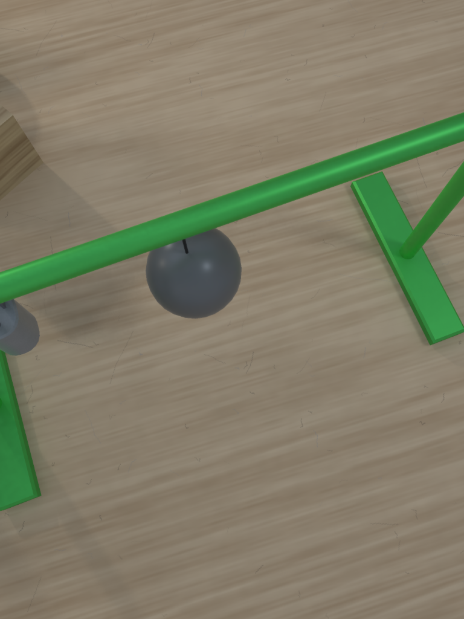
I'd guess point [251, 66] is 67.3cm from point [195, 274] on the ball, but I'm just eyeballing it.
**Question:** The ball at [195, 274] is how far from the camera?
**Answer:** 28.3cm

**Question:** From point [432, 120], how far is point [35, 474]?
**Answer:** 47.4cm

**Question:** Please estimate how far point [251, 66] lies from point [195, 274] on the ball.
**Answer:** 33cm

